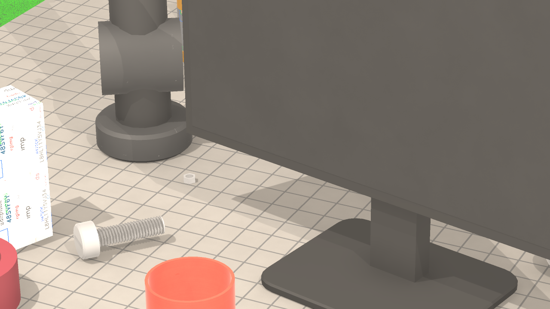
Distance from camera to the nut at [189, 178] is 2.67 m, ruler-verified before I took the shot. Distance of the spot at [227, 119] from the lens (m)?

Around 2.47 m

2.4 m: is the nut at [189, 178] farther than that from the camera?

Yes

